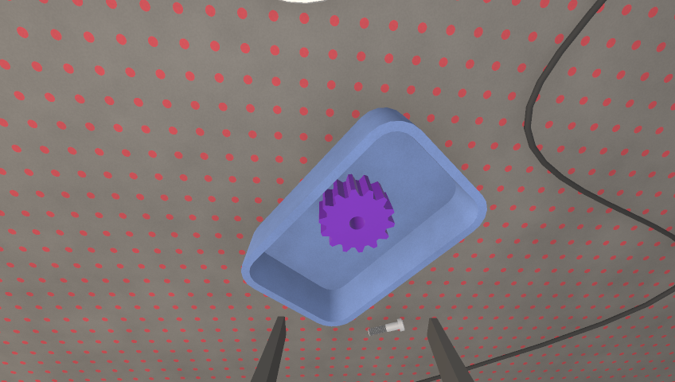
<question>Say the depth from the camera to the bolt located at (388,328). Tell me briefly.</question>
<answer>Roughly 21.7 cm from the viewpoint.</answer>
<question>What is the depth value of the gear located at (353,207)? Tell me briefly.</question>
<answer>Depth: 14.3 cm.</answer>
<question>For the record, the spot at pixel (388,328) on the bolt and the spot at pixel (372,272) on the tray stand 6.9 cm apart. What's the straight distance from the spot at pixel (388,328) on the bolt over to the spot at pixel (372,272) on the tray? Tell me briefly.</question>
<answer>I get 6.9 cm.</answer>
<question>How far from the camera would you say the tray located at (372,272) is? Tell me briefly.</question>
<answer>The camera is 18.3 cm from the tray located at (372,272).</answer>
